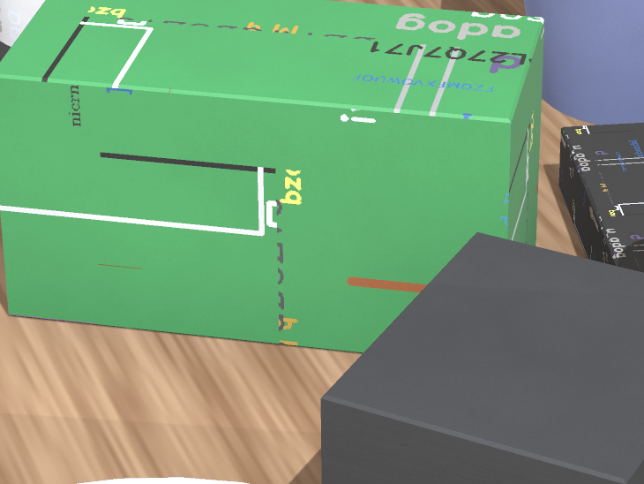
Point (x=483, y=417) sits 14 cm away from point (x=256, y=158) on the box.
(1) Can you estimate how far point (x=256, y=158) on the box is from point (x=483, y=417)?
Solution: 14 cm
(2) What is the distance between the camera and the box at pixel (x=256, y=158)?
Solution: 74.9 cm
